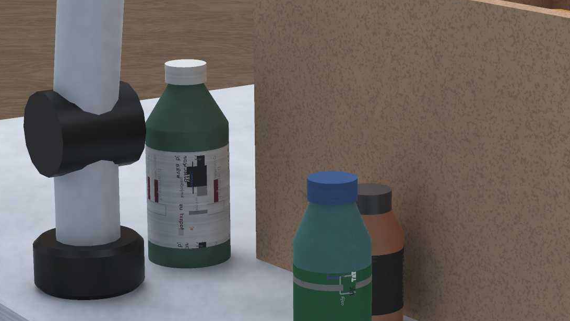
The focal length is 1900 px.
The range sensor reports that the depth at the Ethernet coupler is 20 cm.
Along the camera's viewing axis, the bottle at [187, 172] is 135.7 cm out.
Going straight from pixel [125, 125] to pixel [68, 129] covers 4.3 cm.
